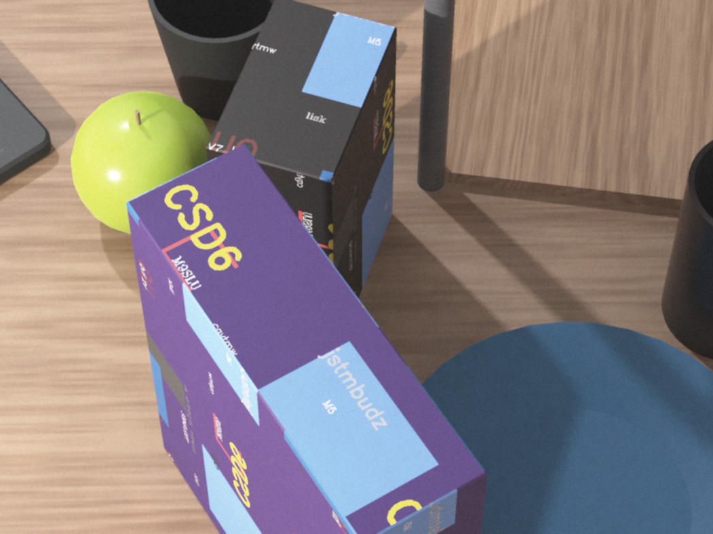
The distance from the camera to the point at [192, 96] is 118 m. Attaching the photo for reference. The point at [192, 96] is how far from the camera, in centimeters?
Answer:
About 118cm, going by the photo. Is 118 m a typo?
